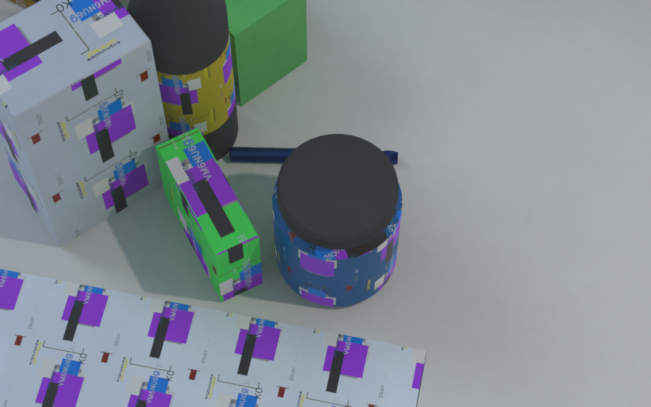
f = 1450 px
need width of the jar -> 3 in
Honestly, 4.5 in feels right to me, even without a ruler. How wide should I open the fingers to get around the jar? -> 3 in
